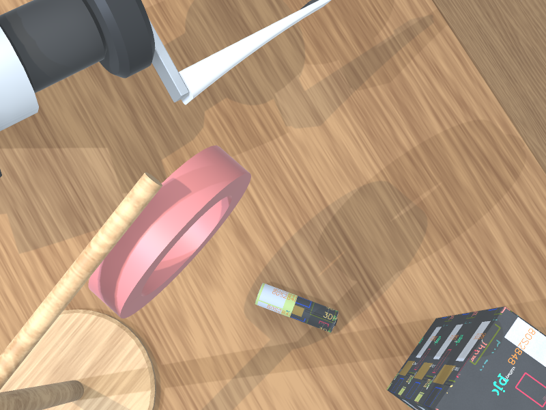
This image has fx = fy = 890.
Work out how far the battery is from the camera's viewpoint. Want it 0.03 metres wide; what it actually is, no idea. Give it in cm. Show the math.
Actual size ≈ 1.7 cm
Endpoints: (293, 318), (301, 297)
Size in the image = √((301 − 293)² + (318 − 297)²) = 22 px
Distance = focal length × actual size / size in the image = 890 × 1.7 / 22 = 68.8 cm
